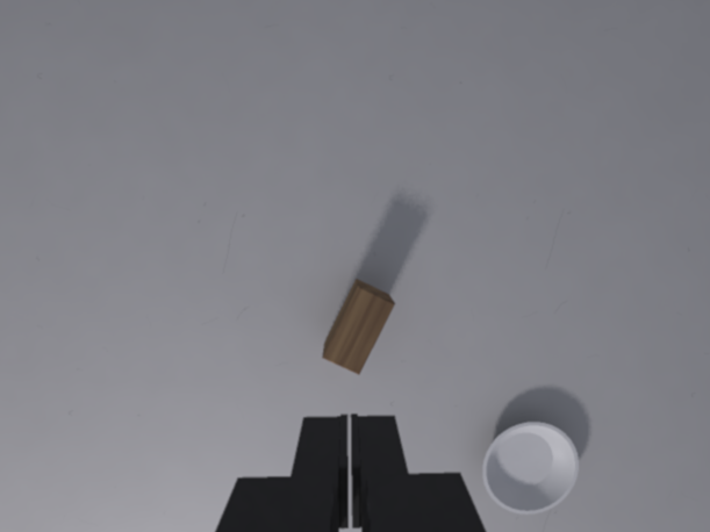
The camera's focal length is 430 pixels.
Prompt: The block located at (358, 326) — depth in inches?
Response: 11.8

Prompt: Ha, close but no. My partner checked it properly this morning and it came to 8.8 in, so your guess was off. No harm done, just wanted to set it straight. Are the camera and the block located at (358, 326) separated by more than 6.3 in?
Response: yep

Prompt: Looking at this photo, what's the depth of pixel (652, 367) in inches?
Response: 10.4

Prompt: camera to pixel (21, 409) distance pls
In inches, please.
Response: 10

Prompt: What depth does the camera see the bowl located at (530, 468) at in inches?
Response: 10.4

